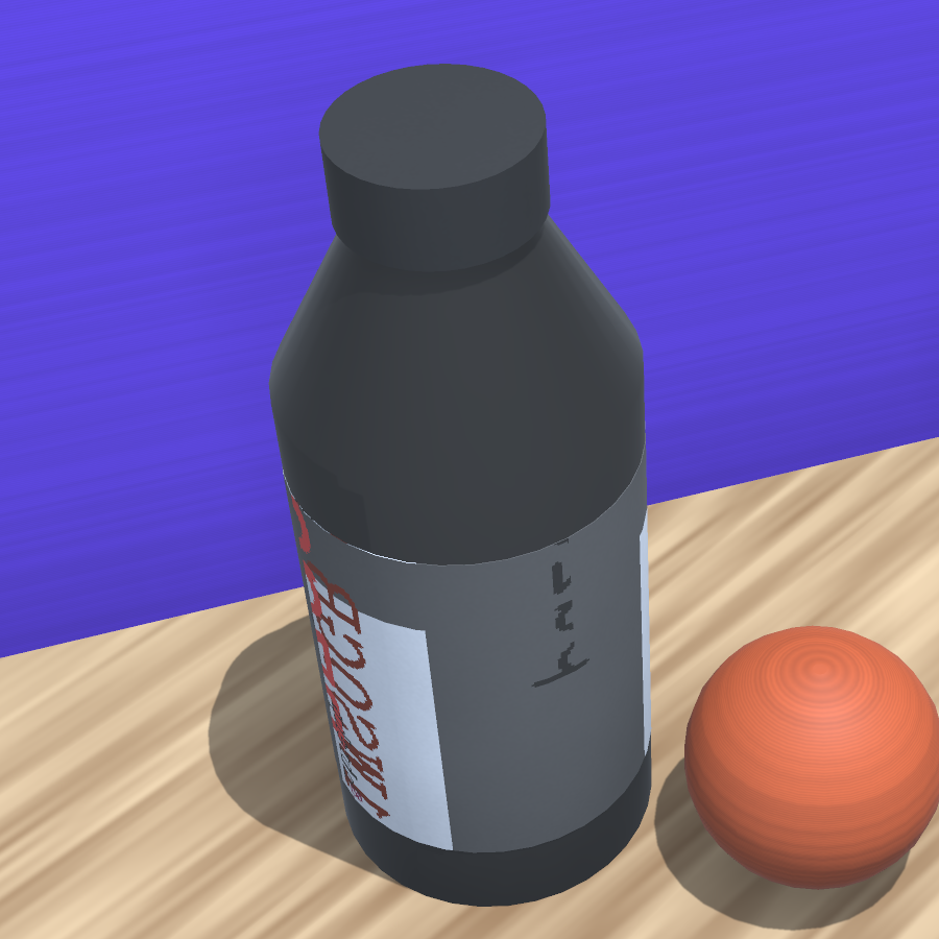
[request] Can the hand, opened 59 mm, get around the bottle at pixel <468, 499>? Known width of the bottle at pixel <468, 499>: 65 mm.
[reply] no
